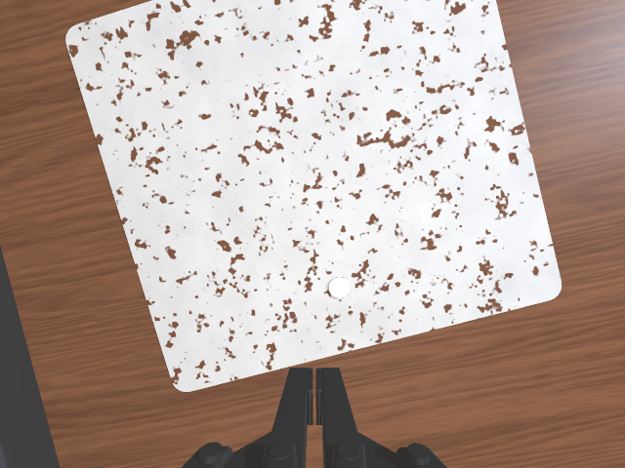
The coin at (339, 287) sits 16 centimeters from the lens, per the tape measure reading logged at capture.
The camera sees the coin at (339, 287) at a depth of 16 centimeters.
